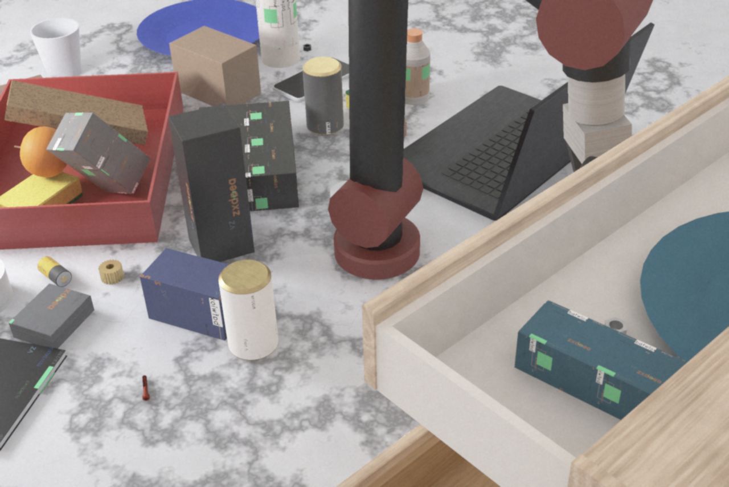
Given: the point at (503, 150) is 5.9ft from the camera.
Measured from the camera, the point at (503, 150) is 5.9ft away.
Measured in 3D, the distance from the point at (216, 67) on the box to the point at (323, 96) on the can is 0.8ft.
